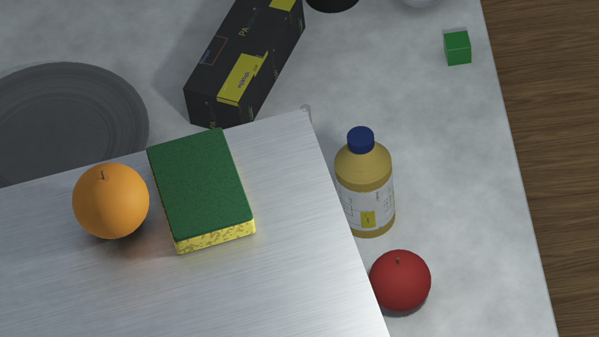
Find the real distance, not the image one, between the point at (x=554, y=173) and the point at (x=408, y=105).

Approximately 0.9 metres.

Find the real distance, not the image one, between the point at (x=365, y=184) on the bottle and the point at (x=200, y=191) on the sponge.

Somewhere around 0.34 metres.

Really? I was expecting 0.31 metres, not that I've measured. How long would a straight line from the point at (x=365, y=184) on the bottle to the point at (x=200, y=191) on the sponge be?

Roughly 0.34 metres in a straight line.

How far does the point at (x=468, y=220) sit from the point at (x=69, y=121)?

approx 0.51 metres

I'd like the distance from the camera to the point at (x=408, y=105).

Estimated at 1.97 metres.

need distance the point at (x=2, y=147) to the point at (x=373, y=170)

Approximately 0.49 metres.

